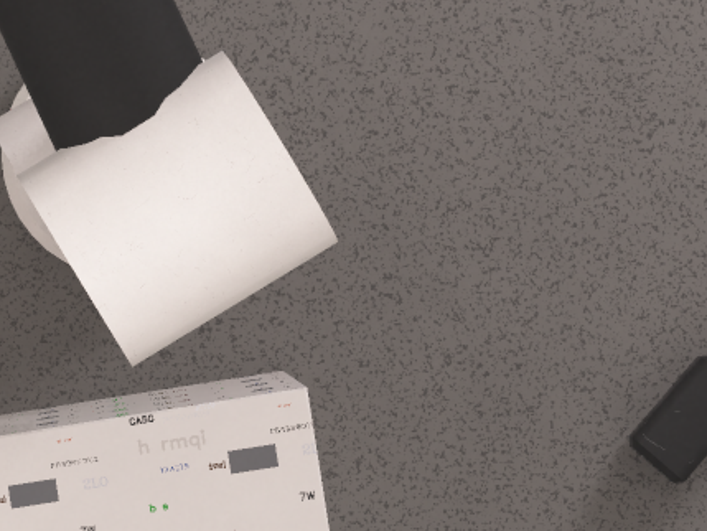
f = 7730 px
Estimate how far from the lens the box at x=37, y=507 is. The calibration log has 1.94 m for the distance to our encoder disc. 2.51 m
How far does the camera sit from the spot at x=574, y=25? 2.79 m
